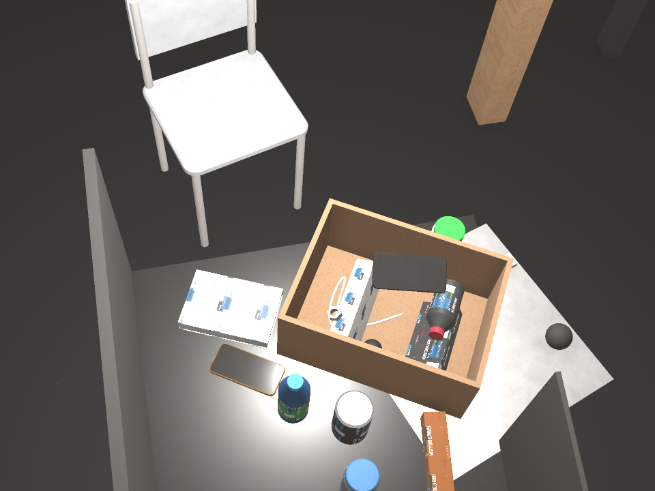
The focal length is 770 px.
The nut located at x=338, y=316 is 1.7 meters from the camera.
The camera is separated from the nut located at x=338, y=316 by 1.7 meters.
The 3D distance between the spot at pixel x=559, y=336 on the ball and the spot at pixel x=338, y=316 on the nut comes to 0.53 meters.
